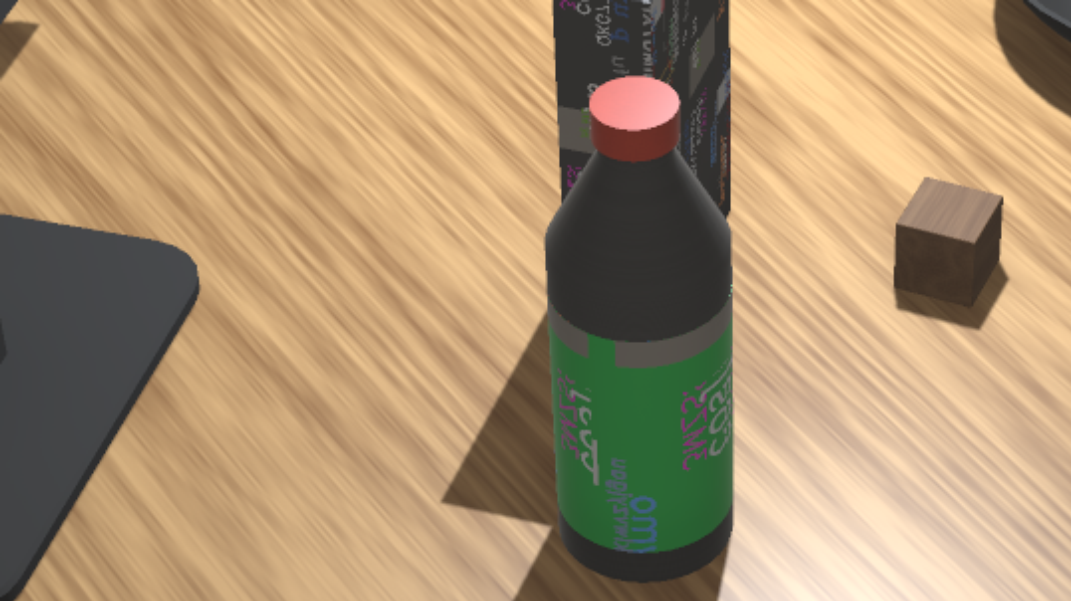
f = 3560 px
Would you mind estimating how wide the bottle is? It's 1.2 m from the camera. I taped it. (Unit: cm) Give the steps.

Depth = 120.0 cm (as stated)
Edge pixels: (550, 330), (731, 328)
Span in the image = √((731 - 550)² + (330 - 328)²) = 181 px
Physical span = depth · span in the image / focal length = 120.0 · 181 / 3560 = 6.1 cm
